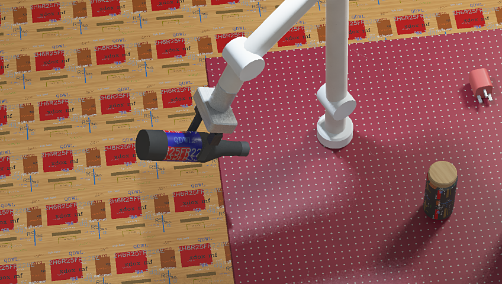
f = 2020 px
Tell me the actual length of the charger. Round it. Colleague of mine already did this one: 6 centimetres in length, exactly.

6 centimetres

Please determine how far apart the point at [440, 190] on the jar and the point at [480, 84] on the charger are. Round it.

31 centimetres

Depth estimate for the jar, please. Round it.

372 centimetres

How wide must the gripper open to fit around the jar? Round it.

6 centimetres

